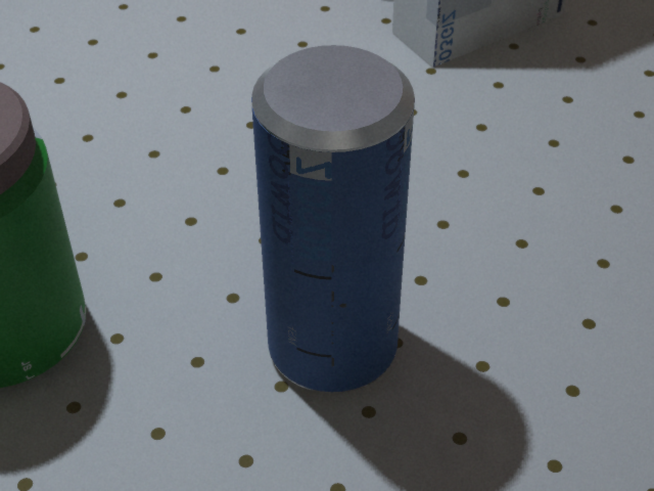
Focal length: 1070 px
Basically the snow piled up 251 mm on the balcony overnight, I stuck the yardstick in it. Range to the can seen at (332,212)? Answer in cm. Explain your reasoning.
Actual size ≈ 5.1 cm
Endpoints: (260, 219), (406, 219)
Size in pixels = 406 − 260 = 146 px
Distance = focal length × actual size ÷ size in pixels = 1070 × 5.1 ÷ 146 = 37.4 cm
